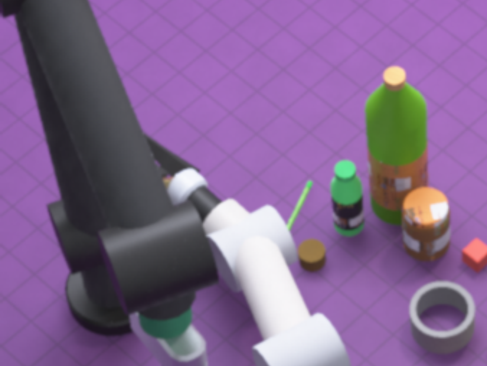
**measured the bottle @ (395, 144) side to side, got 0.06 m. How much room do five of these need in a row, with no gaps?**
0.3 m.

